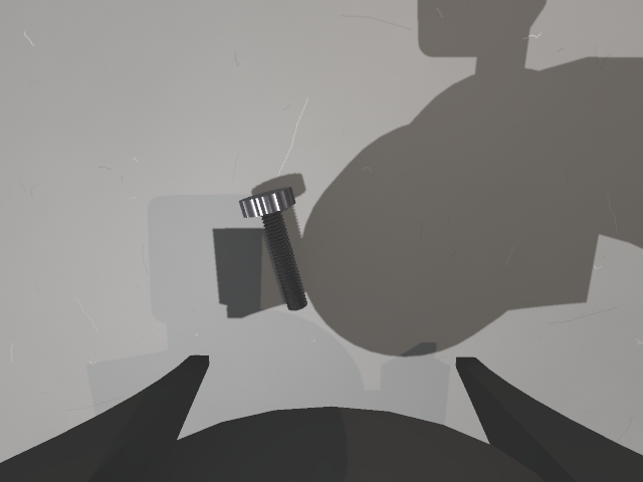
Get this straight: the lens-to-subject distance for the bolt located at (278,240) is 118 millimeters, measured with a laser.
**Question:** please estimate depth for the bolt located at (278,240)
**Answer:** That's given as 118 millimeters.

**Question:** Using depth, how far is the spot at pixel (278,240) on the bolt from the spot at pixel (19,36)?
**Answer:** It comes to 105 millimeters.

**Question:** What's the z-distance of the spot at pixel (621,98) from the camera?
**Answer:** The depth is 117 millimeters.

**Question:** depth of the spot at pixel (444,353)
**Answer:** 141 millimeters.

